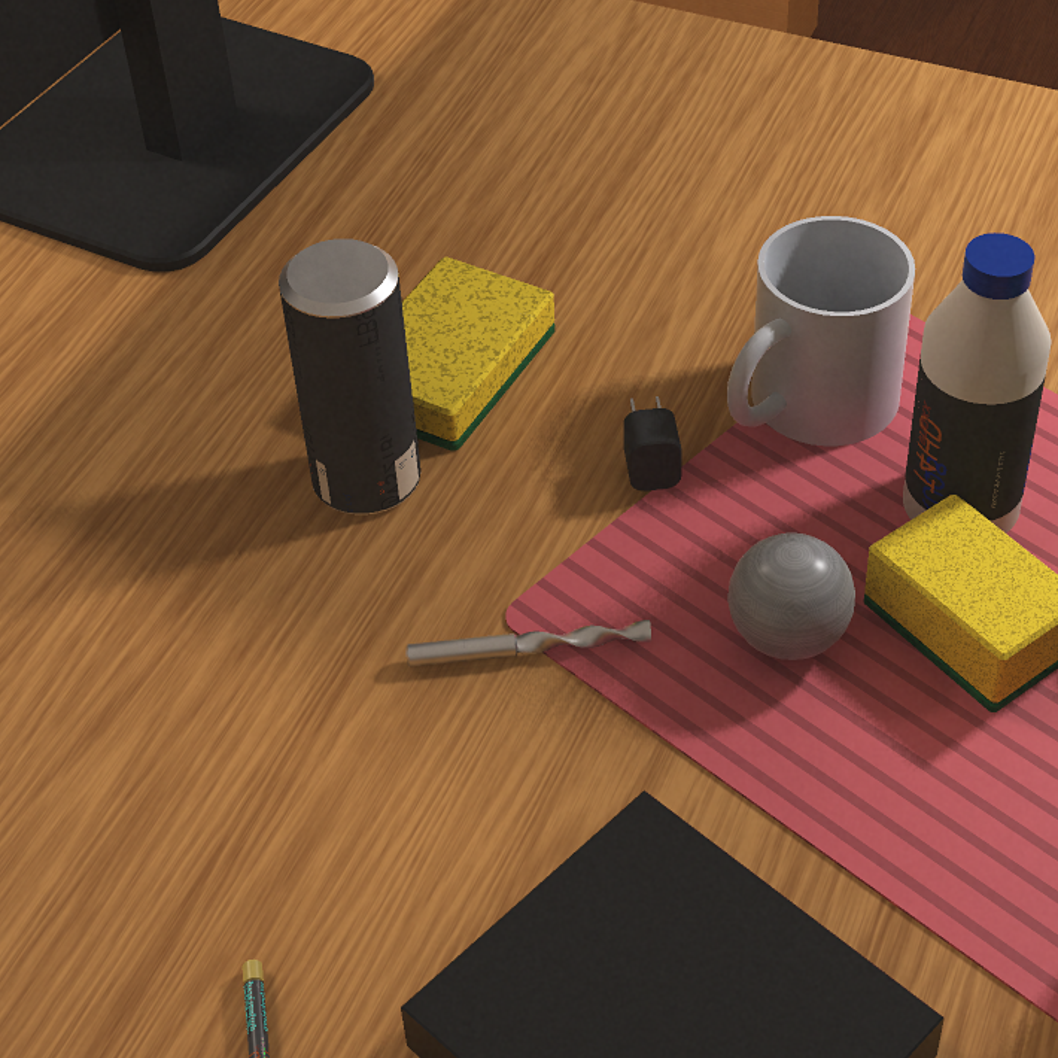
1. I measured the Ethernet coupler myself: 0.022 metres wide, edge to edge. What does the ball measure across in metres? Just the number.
0.055
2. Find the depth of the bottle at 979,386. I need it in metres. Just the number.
0.894
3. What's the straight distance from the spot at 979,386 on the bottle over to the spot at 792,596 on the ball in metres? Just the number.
0.126
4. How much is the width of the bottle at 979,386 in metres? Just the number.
0.056
